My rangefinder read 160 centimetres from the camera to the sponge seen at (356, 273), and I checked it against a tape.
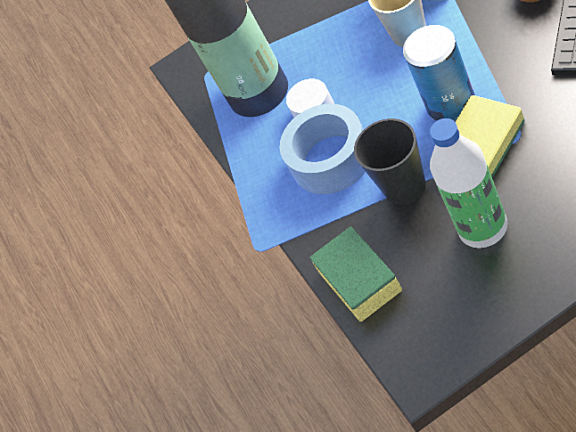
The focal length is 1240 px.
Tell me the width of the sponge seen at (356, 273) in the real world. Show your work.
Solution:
Distance from the camera = 160.0 cm (as stated)
Opposite edges: (334, 291), (377, 255)
Span in the image = sqrt((377 - 334)^2 + (291 - 255)^2) = 56 px
True span = distance from the camera * span in the image / focal length = 160.0 * 56 / 1240 = 7.2 cm
